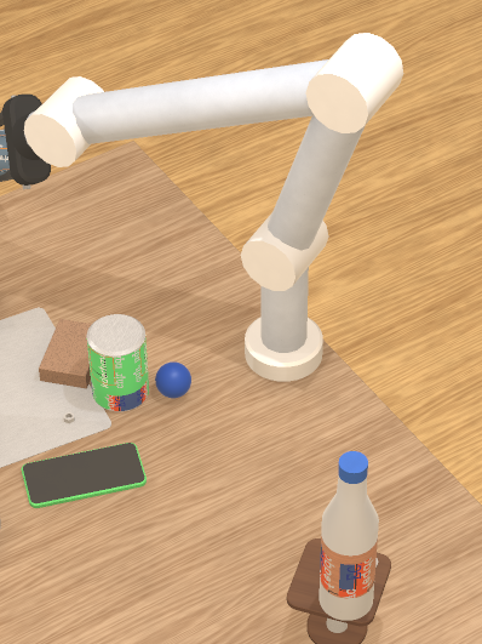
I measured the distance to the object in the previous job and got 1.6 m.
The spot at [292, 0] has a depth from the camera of 4.3 m.
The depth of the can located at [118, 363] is 2.34 m.
